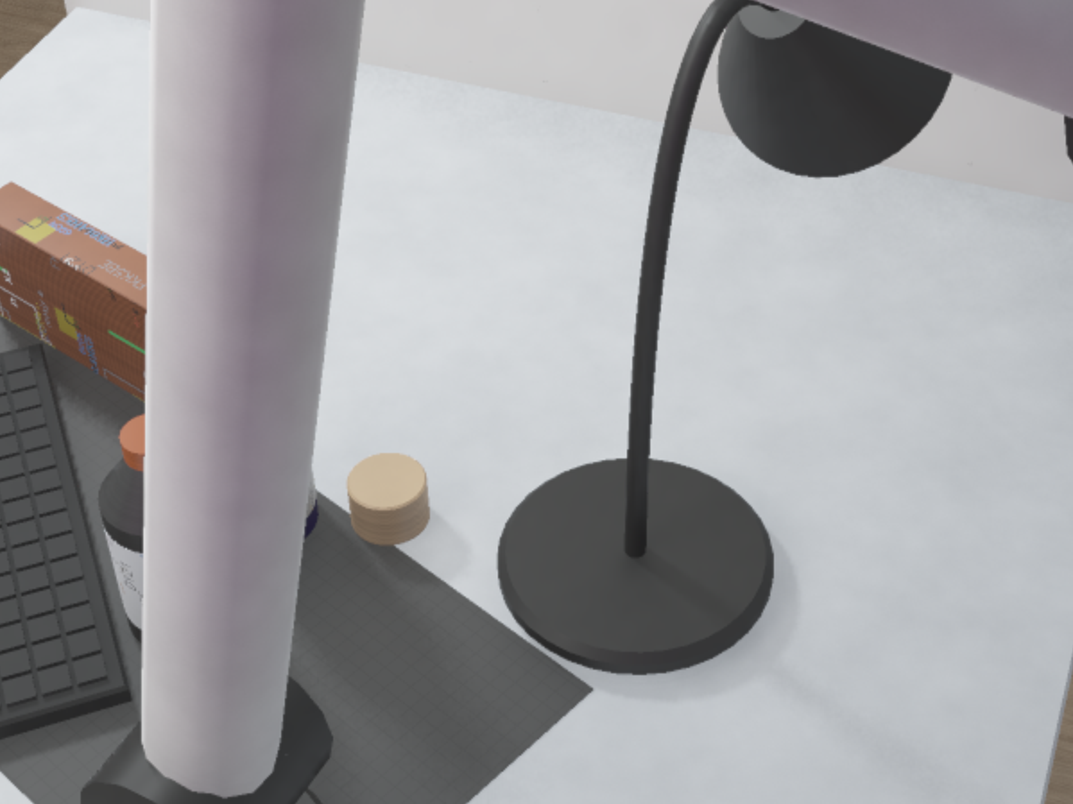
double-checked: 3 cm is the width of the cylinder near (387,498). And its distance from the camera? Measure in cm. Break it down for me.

Actual span ≈ 3.0 cm (given)
Edge pixels: (350, 503), (427, 494)
Apparent span = √((427 - 350)² + (503 - 494)²) = 78 px
Focal length ≈ 1890 px
Depth = focal length · actual span / apparent span = 1890 · 3.0 / 78 = 72.7 cm
